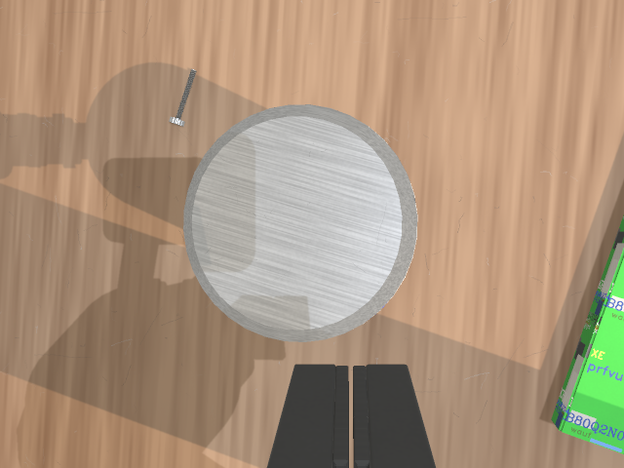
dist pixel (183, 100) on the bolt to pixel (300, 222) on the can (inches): 6
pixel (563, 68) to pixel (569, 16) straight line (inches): 0.9
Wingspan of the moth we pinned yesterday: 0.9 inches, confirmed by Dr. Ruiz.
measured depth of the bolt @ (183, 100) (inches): 11.7
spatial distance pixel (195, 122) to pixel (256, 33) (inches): 2
